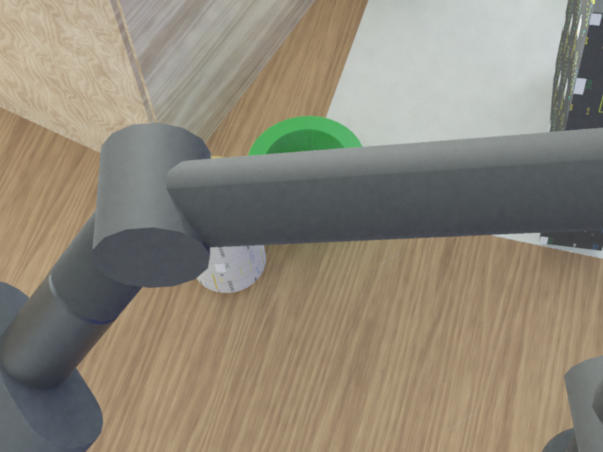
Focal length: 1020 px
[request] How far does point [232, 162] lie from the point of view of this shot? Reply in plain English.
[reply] Roughly 512mm from the viewpoint.
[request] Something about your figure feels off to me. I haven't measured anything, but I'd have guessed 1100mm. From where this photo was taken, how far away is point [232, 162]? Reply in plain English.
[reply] I'd estimate 512mm.
